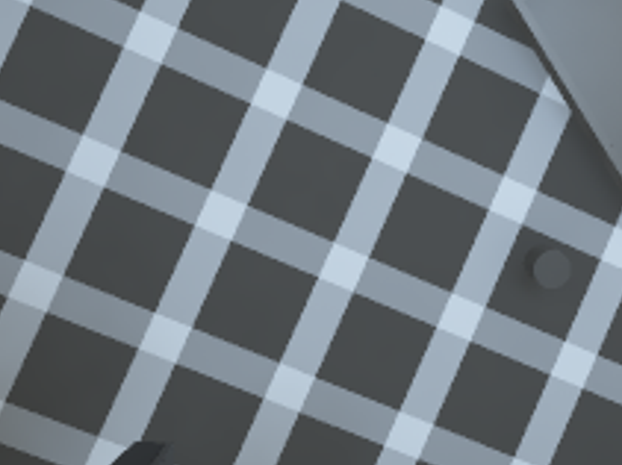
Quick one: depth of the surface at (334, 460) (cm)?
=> 35.1
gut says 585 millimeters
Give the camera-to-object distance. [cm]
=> 35.1
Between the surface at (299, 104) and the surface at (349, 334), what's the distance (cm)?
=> 10.4
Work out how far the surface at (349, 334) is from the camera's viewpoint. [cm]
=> 34.3
